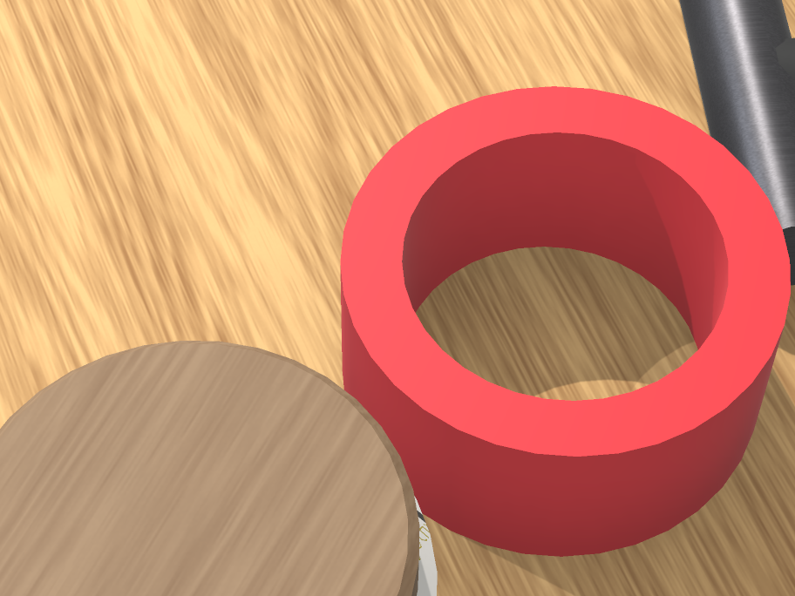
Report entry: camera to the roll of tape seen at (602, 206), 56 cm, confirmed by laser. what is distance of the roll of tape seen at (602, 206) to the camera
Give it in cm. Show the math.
Depth = 56.0 cm (your figure)
There's nothing to calculate: the depth is 56.0 cm.
